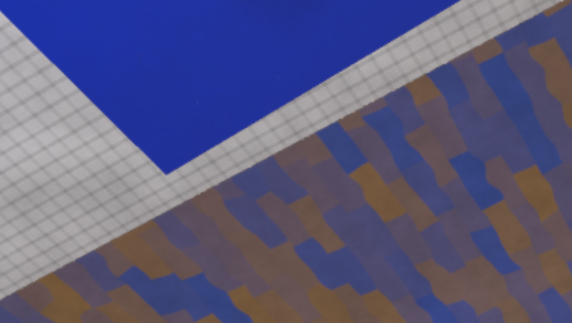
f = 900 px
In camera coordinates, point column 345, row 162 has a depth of 187 cm.
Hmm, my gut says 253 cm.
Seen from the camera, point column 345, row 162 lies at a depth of 187 cm.
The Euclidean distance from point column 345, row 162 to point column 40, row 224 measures 124 cm.
